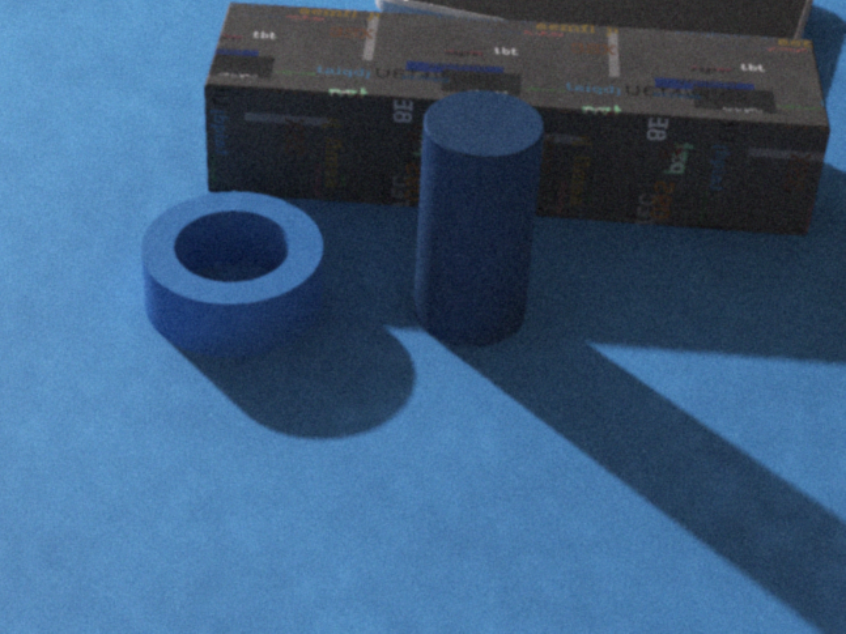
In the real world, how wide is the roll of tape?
~4.8 centimeters.
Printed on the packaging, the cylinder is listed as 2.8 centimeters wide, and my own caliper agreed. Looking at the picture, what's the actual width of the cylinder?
2.8 centimeters.
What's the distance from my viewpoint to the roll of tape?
~43.3 centimeters.
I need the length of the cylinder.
~6.4 centimeters.
